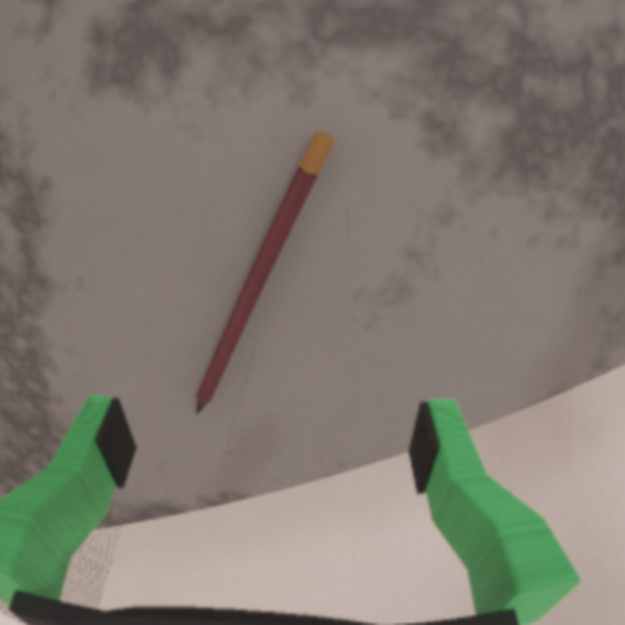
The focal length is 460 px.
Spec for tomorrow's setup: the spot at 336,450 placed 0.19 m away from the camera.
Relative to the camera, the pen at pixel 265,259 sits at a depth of 0.171 m.
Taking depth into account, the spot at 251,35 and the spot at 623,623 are 0.383 m apart.
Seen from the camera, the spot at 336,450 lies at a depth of 0.241 m.
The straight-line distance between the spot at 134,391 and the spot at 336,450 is 0.112 m.
